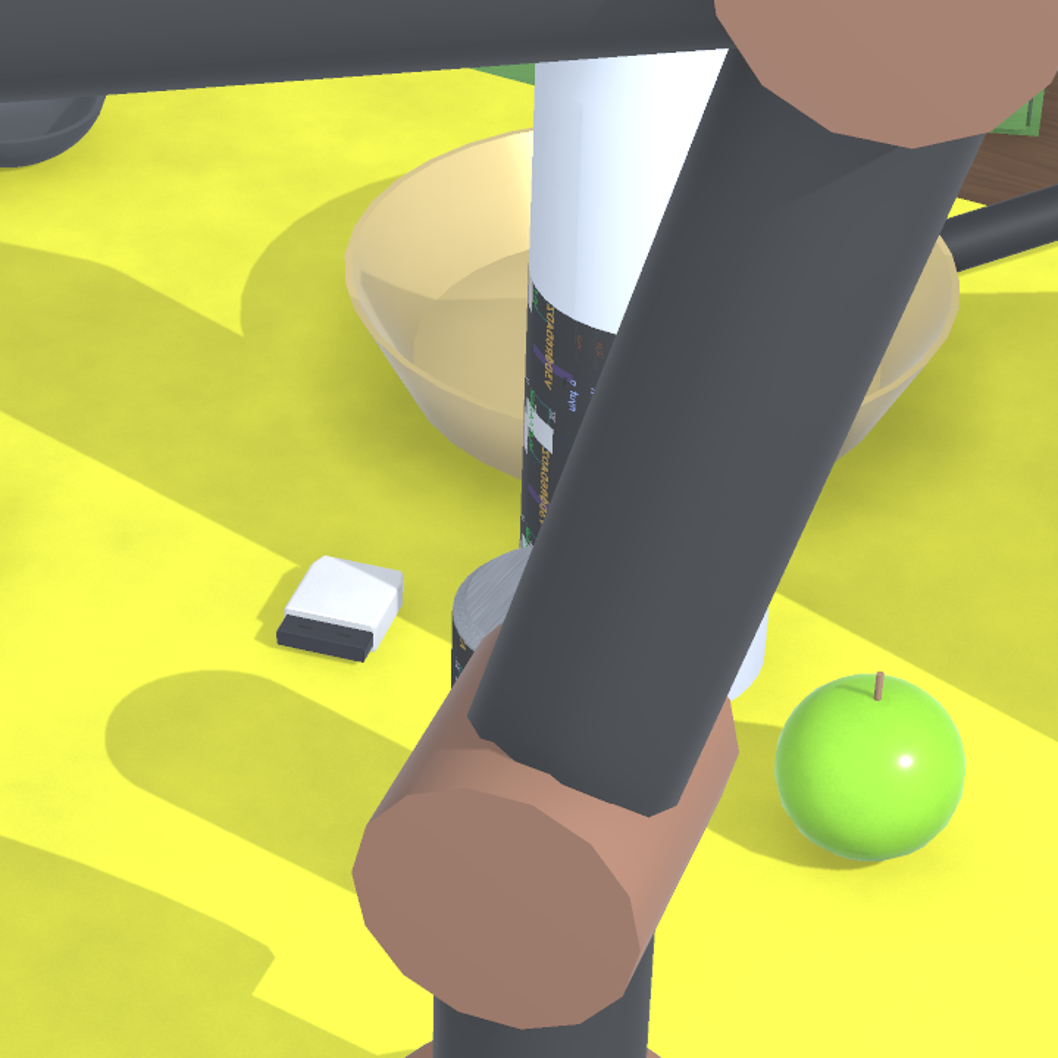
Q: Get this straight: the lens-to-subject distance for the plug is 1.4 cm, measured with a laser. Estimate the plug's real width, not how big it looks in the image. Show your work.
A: 1.4 cm can't be right, so I'll go by the picture.
Distance from the camera ~ 119.7 cm
Opposite edges: (291, 597), (393, 619)
Size in the image = sqrt((393 - 291)**2 + (619 - 597)**2) = 104 px
Focal length ~ 3410 px
Physical size = distance from the camera * size in the image / focal length = 119.7 * 104 / 3410 = 3.7 cm
